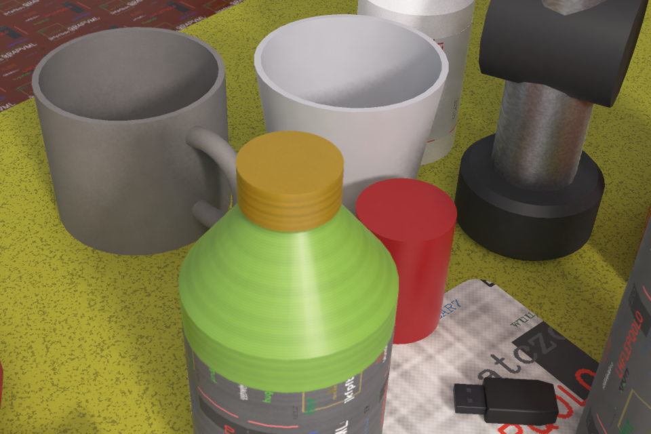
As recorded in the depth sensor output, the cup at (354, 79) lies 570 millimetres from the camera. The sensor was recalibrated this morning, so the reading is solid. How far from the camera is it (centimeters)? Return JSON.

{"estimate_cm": 57}

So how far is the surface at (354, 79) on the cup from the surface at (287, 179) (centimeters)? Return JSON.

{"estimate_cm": 27.6}

